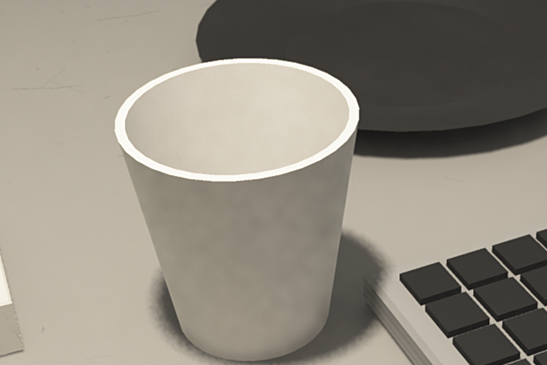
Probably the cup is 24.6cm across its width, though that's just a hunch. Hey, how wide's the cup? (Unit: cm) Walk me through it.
Depth ≈ 35.4 cm
Endpoints: (152, 238), (349, 173)
Apparent span = sqrt((349 - 152)^2 + (238 - 173)^2) = 207 px
Focal length ≈ 1100 px
Actual span = depth * apparent span / focal length = 35.4 * 207 / 1100 = 6.7 cm
